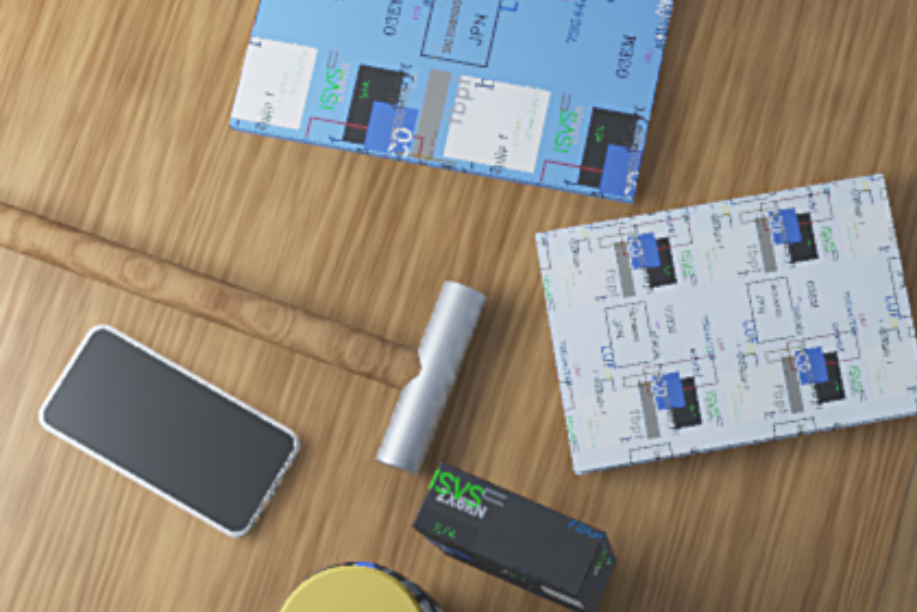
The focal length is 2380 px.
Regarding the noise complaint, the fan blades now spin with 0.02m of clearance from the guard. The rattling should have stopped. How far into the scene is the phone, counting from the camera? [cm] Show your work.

Physical size ≈ 14.3 cm
Opposite edges: (65, 370), (275, 491)
Size in pixels = √((275 - 65)² + (491 - 370)²) = 242 px
Distance from the camera = focal length · physical size / size in pixels = 2380 · 14.3 / 242 = 140.6 cm
